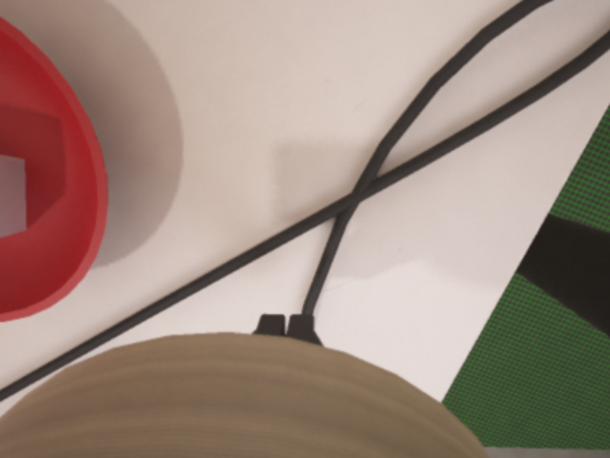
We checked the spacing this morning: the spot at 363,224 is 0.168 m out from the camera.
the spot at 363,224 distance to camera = 0.168 m
